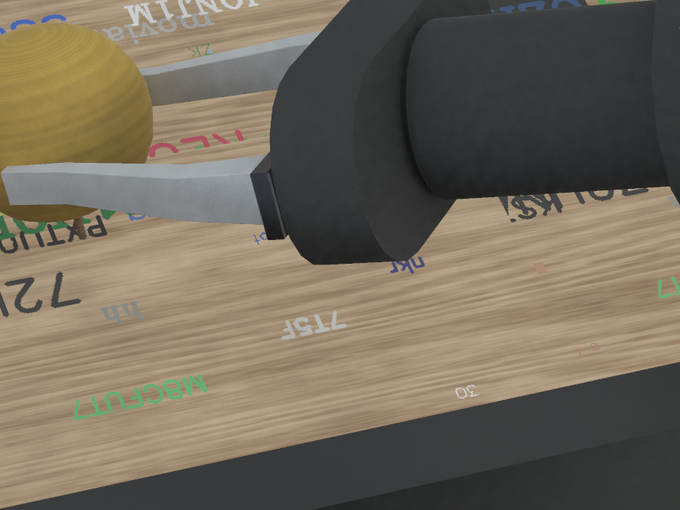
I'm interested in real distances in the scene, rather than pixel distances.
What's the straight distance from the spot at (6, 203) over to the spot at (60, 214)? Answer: I get 0.017 meters.
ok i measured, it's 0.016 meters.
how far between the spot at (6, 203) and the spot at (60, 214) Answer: 0.016 meters, going by the figure you gave.
